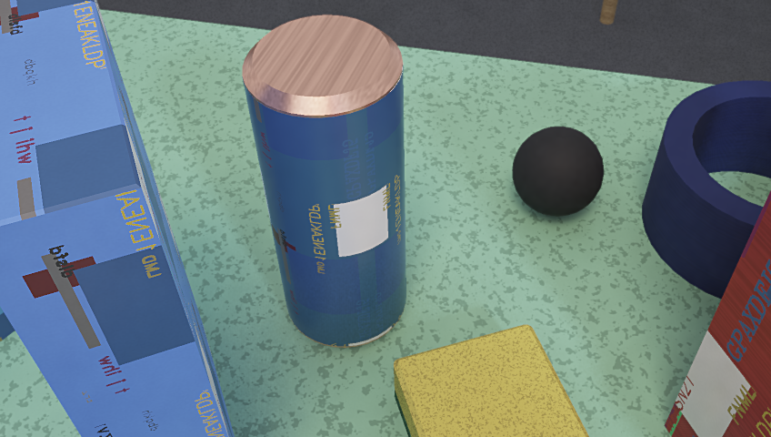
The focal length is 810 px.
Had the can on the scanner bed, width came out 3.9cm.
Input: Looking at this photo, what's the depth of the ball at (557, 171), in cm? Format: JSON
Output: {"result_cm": 28.2}
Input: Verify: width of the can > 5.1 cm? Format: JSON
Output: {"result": false}
